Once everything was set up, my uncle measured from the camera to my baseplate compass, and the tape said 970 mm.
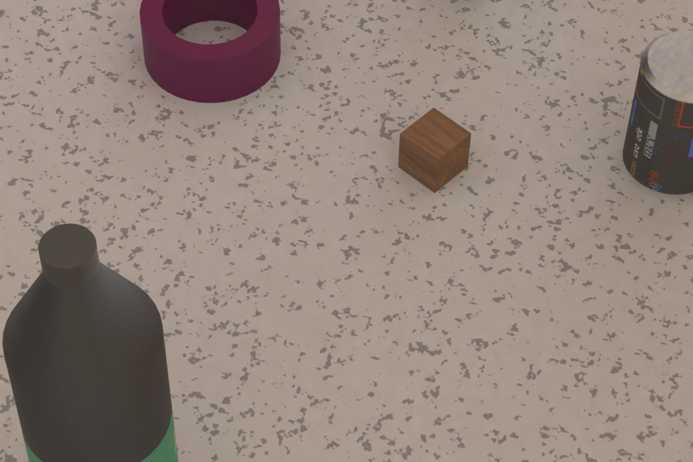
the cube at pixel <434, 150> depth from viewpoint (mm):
1323
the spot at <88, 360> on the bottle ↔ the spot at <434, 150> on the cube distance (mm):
455
